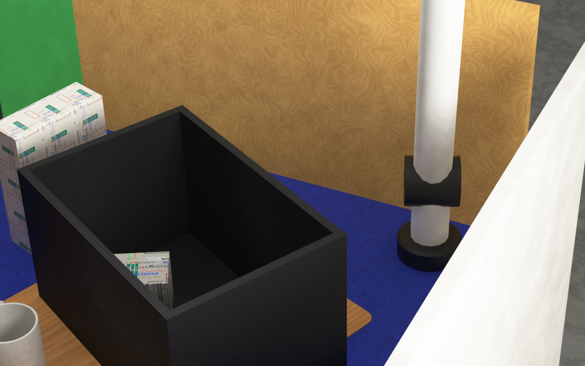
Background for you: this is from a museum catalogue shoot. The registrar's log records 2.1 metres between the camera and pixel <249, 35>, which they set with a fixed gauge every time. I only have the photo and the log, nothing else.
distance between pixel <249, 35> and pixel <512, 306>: 0.7 metres
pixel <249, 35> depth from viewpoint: 2.1 metres
